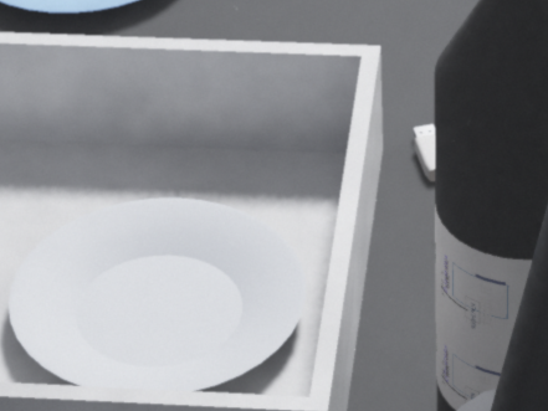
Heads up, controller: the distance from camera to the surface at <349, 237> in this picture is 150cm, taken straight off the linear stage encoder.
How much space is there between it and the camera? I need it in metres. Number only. 1.5
